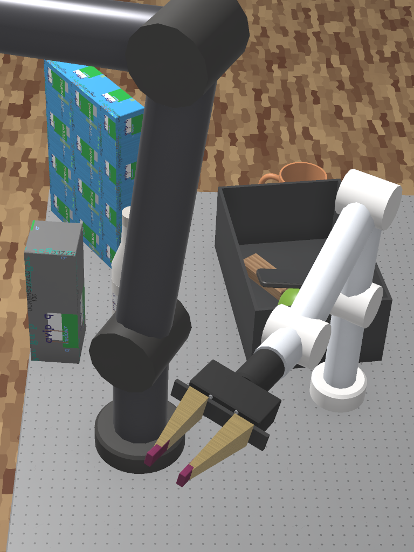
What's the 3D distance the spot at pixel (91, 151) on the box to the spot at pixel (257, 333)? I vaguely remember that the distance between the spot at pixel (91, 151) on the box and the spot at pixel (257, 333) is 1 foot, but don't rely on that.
1.3 feet
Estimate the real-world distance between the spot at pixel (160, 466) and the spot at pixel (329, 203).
1.9 feet
